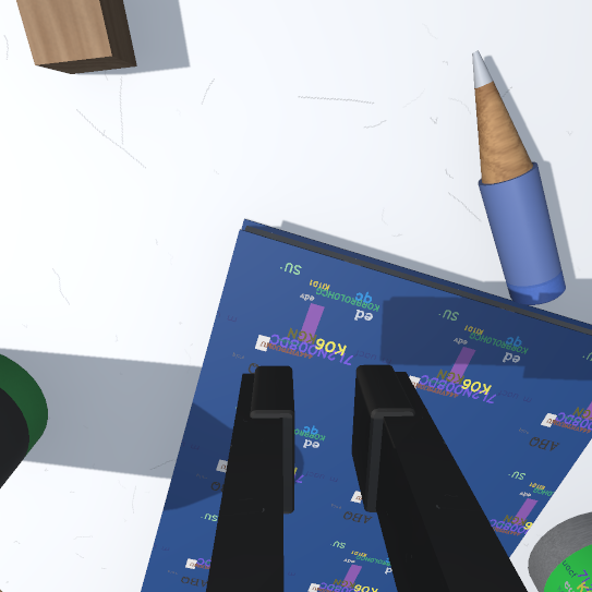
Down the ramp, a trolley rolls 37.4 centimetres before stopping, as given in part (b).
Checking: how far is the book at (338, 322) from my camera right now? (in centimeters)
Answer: Roughly 15.5 centimetres from the viewpoint.
